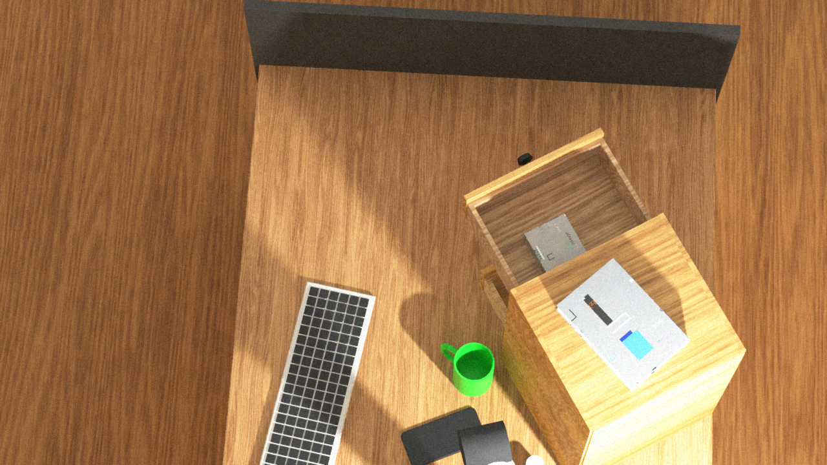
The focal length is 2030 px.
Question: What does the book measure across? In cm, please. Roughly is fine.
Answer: approximately 13 centimeters

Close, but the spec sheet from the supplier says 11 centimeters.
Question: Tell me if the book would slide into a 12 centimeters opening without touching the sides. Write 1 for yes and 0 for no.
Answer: 1

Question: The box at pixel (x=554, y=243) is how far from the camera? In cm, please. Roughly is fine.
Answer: approximately 292 centimeters

